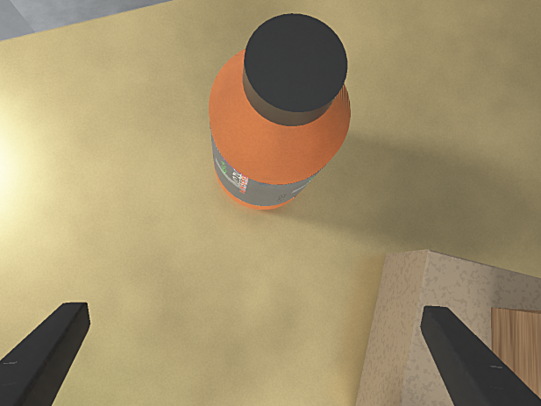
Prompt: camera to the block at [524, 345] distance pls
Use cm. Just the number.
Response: 17.8

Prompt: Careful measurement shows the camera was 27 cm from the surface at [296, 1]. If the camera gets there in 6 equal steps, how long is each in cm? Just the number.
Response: 4.5

